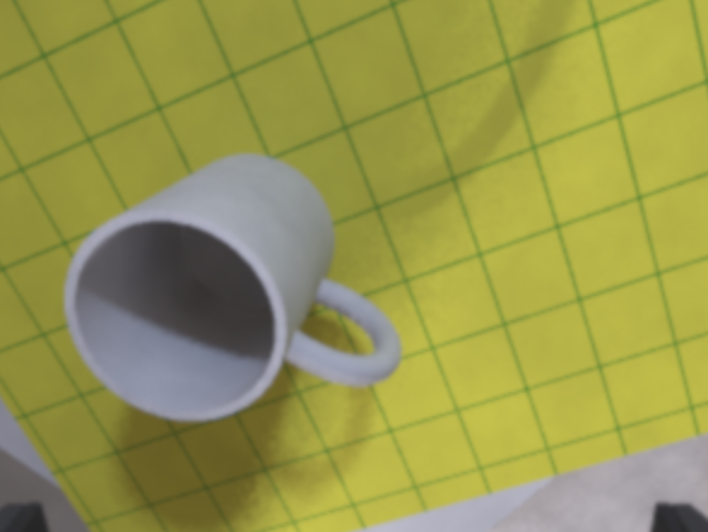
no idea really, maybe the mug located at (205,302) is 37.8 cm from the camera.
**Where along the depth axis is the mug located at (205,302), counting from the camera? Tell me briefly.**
About 30.6 cm.

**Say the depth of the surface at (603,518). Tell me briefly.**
Roughly 138.4 cm.

